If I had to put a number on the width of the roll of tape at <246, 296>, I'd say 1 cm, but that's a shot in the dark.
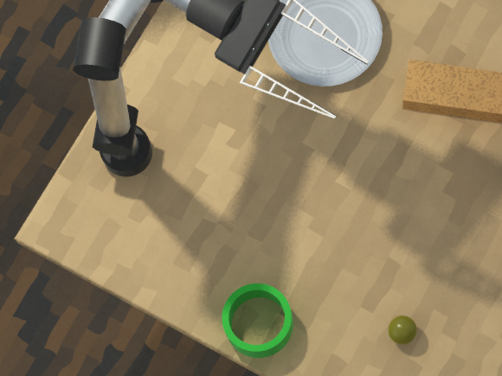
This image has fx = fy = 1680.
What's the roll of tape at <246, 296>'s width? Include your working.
Distance from the camera ≈ 227.1 cm
Opposite edges: (226, 335), (288, 305)
Apparent size = √((288 - 226)² + (335 - 305)²) = 69 px
Real size = distance from the camera · apparent size / focal length = 227.1 · 69 / 1680 = 9.3 cm
